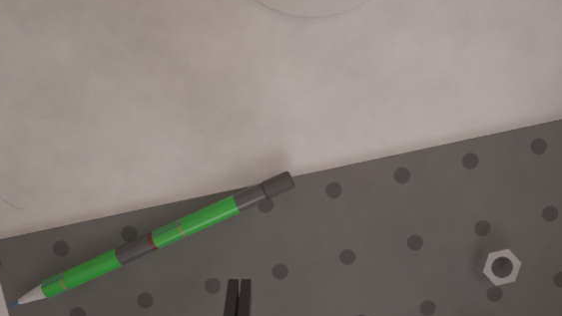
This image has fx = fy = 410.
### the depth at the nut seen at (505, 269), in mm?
200 millimetres

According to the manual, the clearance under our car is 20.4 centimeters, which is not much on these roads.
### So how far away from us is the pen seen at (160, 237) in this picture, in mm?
188 millimetres

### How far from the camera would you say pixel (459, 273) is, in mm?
203 millimetres

